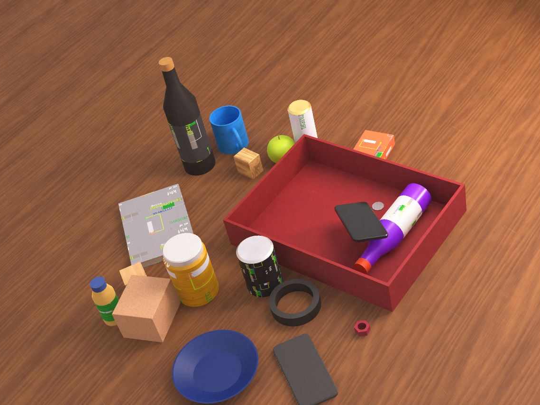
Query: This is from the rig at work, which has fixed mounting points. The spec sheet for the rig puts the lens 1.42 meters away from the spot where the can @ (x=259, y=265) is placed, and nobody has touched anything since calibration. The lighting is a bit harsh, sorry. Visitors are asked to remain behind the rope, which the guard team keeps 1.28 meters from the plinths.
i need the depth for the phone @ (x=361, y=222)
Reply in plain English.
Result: The camera is 1.47 meters from the phone @ (x=361, y=222).
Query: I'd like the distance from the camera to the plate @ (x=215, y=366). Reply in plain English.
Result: 1.39 meters from the camera.
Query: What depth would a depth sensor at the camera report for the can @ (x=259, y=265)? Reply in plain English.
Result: From what you told me, 1.42 meters.
